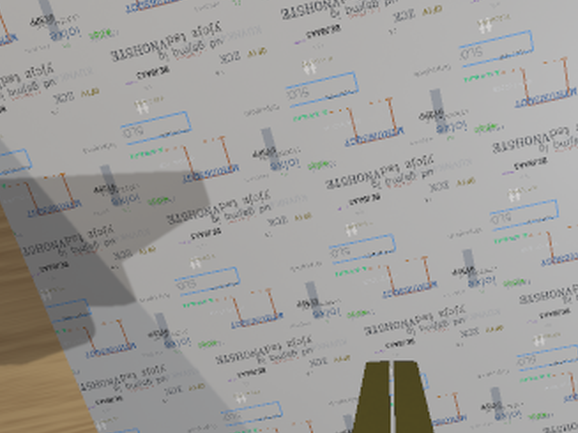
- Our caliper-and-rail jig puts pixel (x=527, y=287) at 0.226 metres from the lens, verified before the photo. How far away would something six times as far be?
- 1.356 metres
